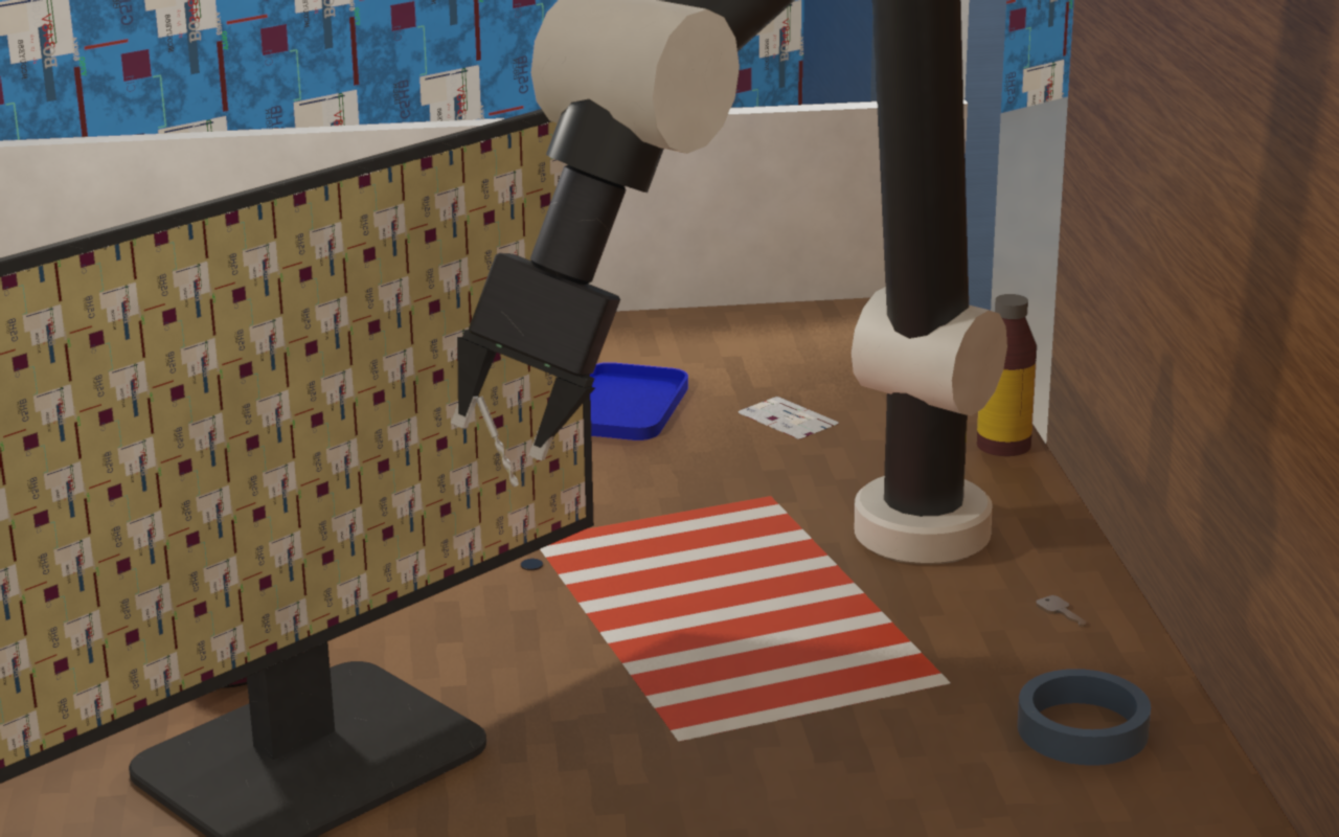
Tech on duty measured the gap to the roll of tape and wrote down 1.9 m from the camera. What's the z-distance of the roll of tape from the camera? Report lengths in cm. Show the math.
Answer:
Depth = 190.0 cm (given)
No estimate is needed, so the answer is 190.0 cm.
